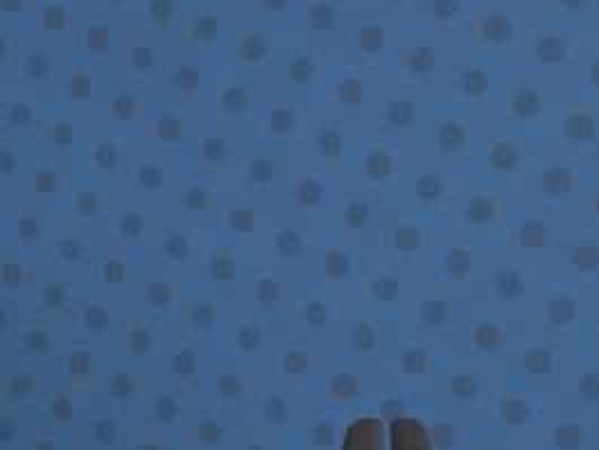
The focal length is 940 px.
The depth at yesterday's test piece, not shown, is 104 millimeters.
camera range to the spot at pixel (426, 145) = 141 millimeters
